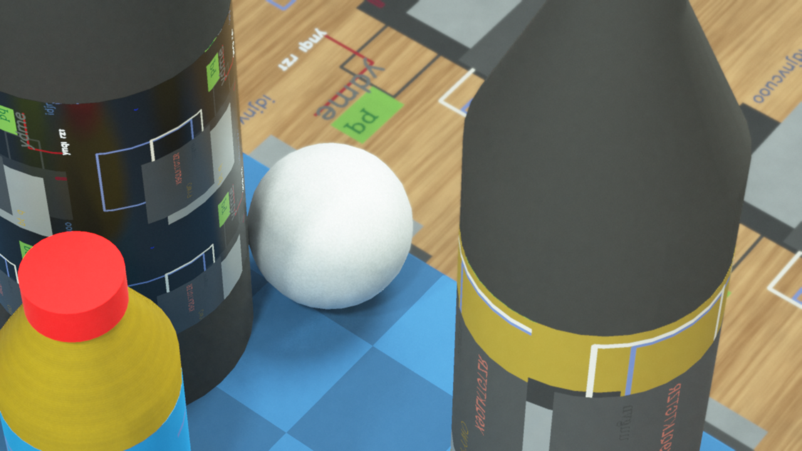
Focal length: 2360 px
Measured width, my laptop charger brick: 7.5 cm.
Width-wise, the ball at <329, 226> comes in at 5.5 cm.
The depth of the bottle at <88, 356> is 67 cm.
